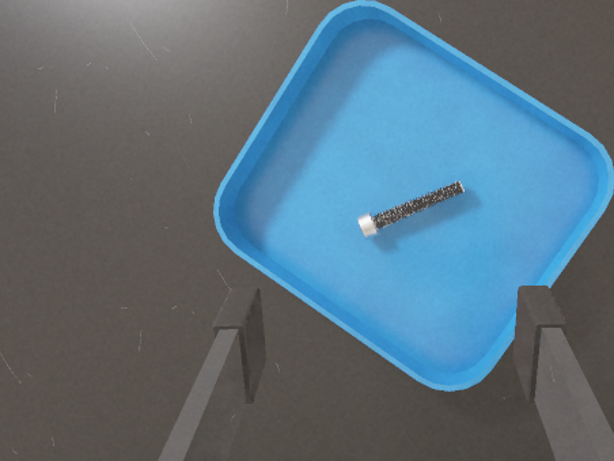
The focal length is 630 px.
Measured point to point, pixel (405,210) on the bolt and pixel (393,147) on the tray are 4cm apart.
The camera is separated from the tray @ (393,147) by 38.1cm.
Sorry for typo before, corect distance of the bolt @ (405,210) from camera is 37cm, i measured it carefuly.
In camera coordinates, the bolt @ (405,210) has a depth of 37cm.
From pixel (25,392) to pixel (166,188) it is 17.5cm.
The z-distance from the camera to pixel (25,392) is 45.4cm.
